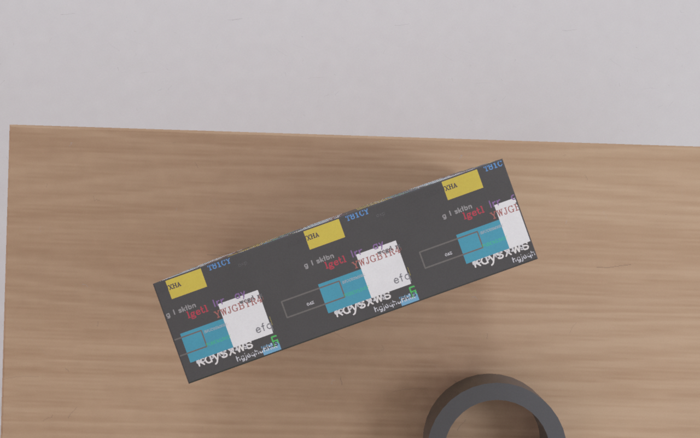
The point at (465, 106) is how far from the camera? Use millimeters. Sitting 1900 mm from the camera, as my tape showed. 1900 mm
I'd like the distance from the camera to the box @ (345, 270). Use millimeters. 757 mm
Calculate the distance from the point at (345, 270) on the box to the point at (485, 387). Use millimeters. 304 mm
